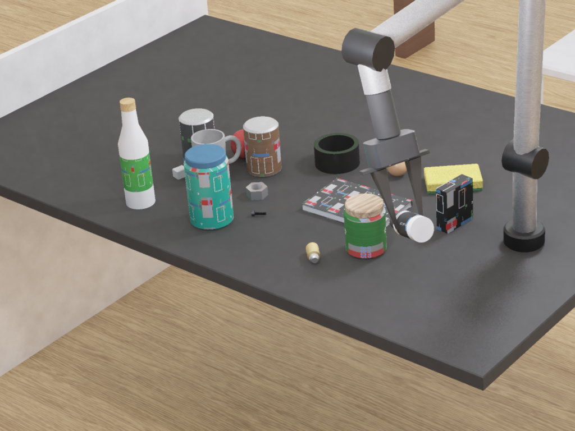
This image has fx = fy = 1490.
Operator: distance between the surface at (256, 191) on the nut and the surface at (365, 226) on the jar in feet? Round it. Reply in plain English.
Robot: It's about 1 foot.
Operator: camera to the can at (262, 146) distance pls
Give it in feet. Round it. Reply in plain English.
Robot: About 10 feet.
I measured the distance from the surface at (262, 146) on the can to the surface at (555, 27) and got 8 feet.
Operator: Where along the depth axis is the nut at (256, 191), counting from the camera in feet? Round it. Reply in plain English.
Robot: Depth: 10 feet.
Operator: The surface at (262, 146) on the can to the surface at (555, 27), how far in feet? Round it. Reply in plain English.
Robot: Based on your figure, 8 feet.
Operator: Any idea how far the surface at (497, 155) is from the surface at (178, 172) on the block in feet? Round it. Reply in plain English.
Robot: It comes to 2 feet.
